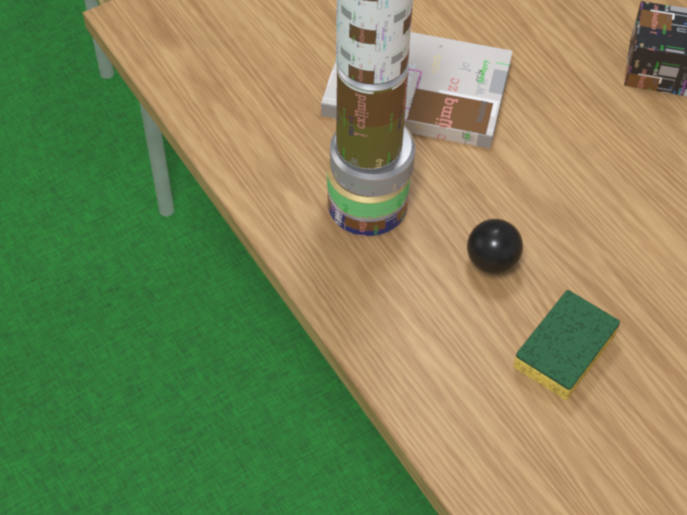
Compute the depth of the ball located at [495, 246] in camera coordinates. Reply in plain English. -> The z-distance from the camera to the ball located at [495, 246] is 125.5 centimetres.
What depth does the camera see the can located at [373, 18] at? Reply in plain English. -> The range from the camera to the can located at [373, 18] is 106.7 centimetres.
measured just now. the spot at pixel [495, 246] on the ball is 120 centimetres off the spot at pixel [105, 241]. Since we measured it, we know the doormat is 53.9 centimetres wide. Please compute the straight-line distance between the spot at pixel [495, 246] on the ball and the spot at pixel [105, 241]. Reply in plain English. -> The segment joining the spot at pixel [495, 246] on the ball and the spot at pixel [105, 241] has a length of 120 centimetres.
